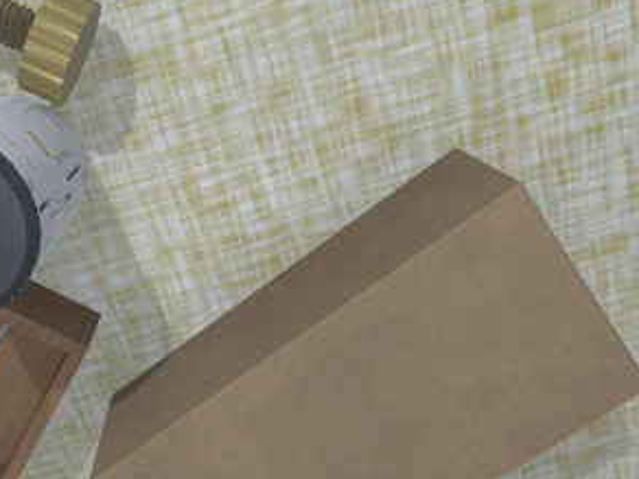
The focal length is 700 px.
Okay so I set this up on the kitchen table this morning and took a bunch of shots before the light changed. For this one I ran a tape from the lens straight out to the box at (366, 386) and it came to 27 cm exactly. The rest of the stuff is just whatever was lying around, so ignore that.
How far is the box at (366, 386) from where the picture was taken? 27 cm
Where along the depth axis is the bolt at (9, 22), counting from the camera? 25.5 cm
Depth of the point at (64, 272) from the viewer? 31.3 cm
